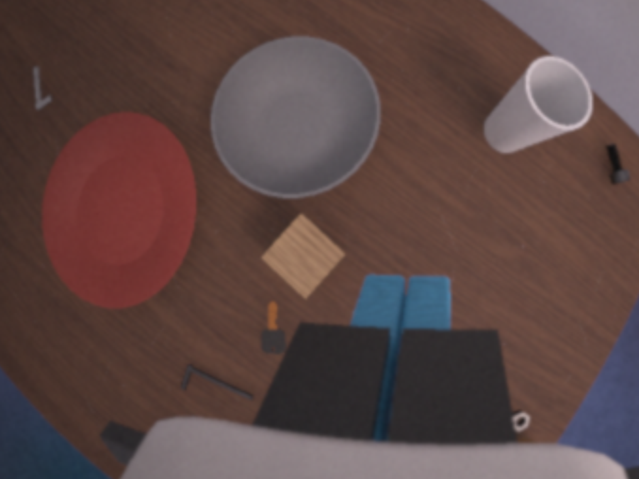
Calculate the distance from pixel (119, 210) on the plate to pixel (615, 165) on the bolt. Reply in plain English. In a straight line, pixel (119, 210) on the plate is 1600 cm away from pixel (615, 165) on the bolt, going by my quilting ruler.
Roughly 53.9 cm. The 1600 cm figure must have the wrong number or unit.

